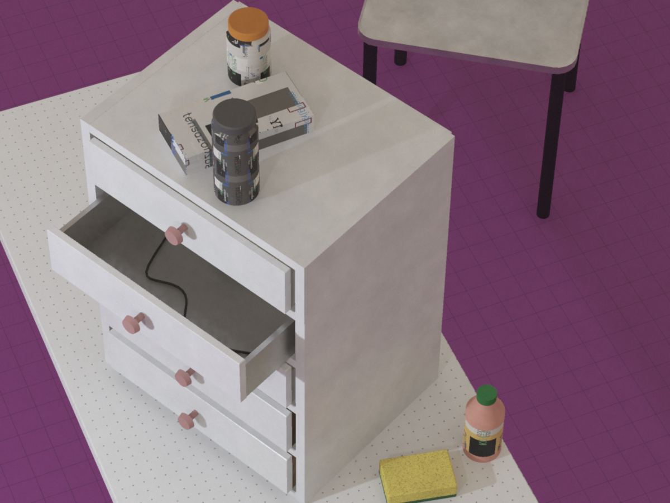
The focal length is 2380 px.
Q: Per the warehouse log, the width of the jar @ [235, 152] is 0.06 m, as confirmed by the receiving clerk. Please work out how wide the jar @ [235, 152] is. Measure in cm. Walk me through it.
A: True size = 6.0 cm (from the question)
So the width is 6.0 cm.
